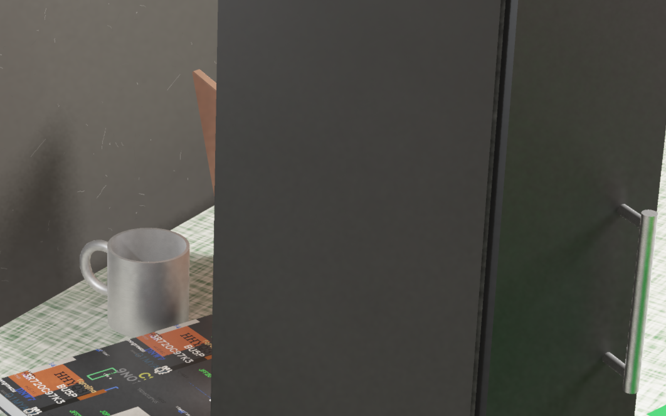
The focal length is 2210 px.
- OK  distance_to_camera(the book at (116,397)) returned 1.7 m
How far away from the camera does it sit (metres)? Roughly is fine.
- 1.7 m
